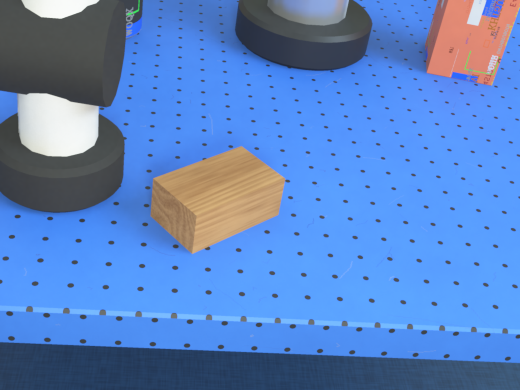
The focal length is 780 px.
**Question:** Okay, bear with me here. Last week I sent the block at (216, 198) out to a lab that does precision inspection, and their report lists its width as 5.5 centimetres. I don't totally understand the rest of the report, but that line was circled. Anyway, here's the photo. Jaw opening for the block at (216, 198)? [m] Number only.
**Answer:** 0.055

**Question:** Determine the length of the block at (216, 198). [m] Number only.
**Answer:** 0.086

